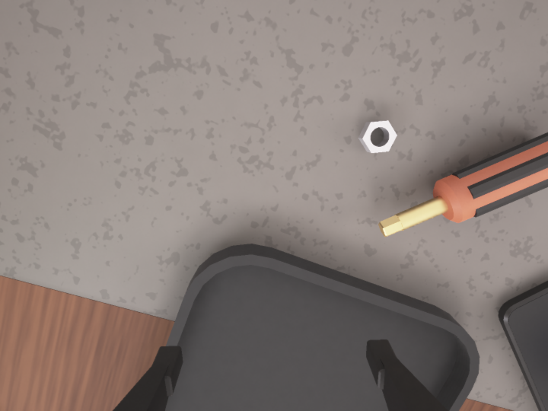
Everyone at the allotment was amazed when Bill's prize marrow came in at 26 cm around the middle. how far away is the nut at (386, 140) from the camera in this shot It's roughly 18.9 cm from the lens.
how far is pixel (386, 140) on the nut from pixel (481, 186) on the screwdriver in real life About 5.2 cm apart.
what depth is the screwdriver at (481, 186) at Roughly 17.6 cm.
